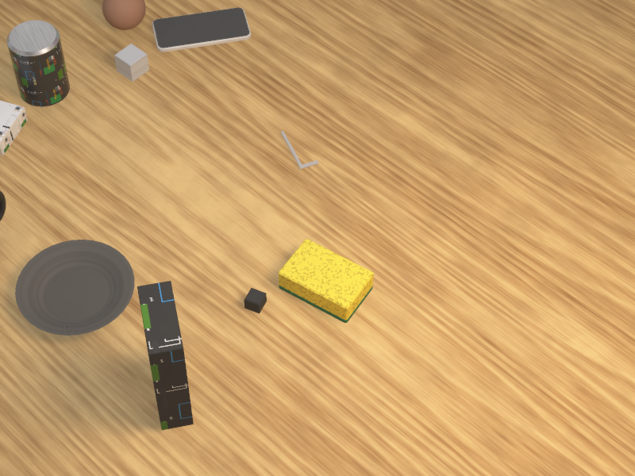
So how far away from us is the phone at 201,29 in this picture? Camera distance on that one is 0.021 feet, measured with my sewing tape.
Roughly 6.1 feet. The 0.021 feet figure must have the wrong number or unit.
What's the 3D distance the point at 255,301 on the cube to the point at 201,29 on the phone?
1.7 feet
